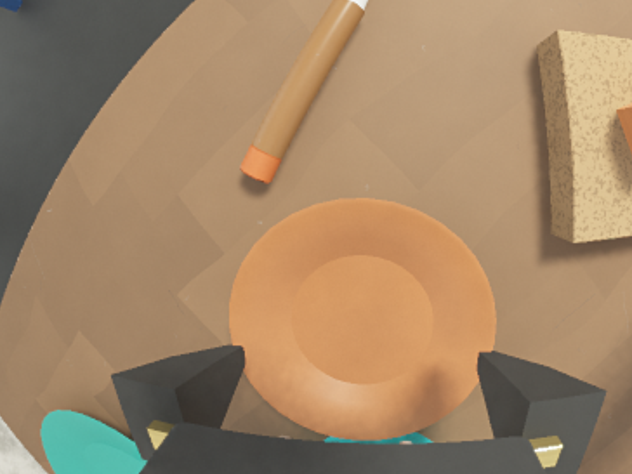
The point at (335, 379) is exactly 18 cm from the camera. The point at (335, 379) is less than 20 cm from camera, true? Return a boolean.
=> true
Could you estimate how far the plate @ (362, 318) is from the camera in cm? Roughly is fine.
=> 17 cm
